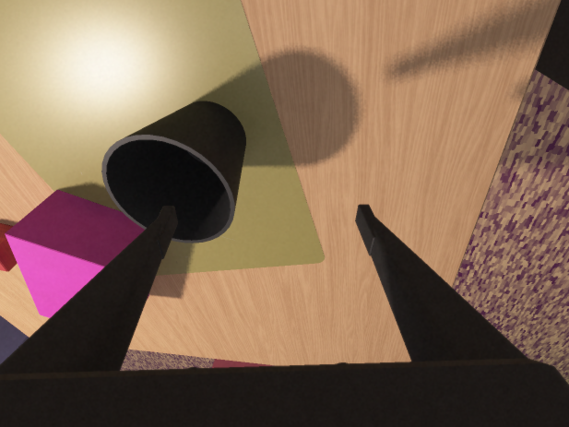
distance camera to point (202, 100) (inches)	9.5
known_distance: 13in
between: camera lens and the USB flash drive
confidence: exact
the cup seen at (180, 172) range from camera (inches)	10.2
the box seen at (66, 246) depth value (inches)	11.7
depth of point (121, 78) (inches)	9.4
